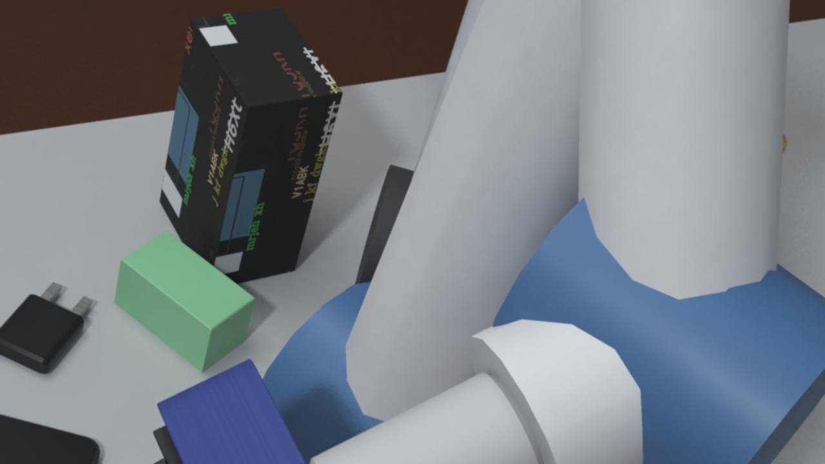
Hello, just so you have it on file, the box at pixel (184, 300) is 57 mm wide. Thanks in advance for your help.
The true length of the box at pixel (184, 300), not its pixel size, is 91 mm.
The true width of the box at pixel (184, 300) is 57 mm.
